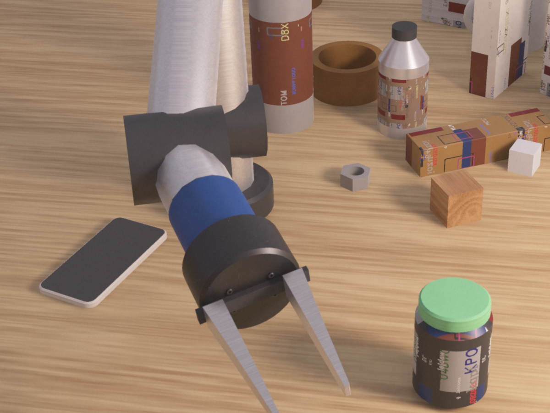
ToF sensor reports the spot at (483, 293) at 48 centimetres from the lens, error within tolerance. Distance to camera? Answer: 48 centimetres
